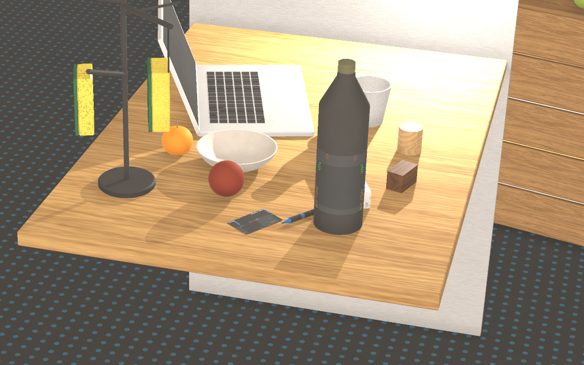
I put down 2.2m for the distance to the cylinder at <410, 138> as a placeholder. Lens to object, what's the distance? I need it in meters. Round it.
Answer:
2.8
